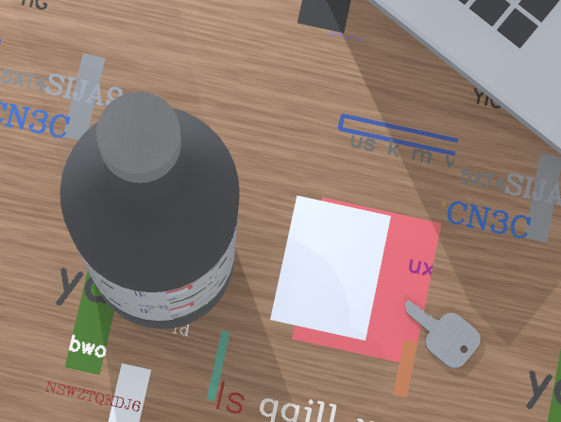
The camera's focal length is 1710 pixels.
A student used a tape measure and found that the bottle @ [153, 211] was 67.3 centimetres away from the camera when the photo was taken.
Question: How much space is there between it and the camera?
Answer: 67.3 centimetres from the camera.

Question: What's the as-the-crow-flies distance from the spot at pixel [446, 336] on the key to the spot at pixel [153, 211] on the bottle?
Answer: I get 27.5 centimetres.

